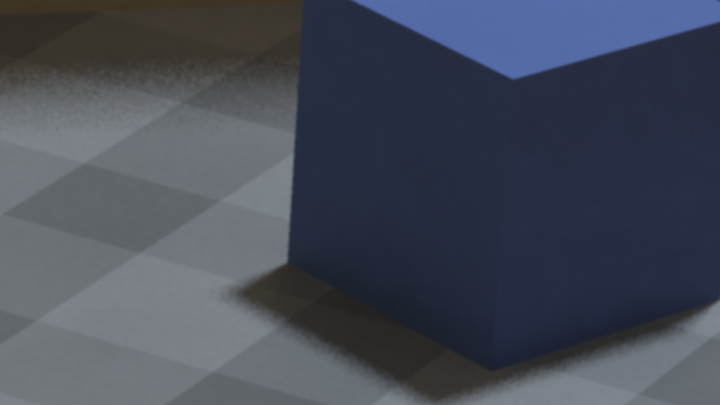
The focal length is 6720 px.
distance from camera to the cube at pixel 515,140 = 72cm
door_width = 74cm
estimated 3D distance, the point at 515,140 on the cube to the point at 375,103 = 2cm
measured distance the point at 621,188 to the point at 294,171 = 4cm
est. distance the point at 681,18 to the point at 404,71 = 3cm
